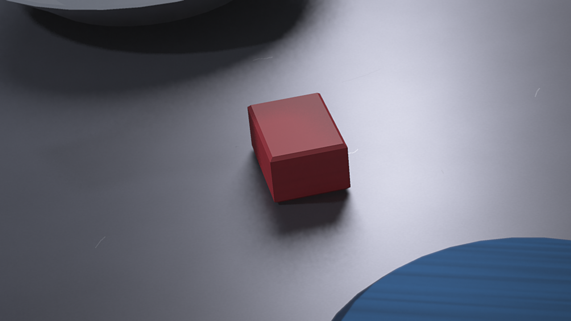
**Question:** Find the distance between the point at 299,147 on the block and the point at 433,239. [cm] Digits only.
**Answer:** 5.5

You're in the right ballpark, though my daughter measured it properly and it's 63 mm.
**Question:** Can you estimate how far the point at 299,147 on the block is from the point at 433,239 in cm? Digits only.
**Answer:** 6.3

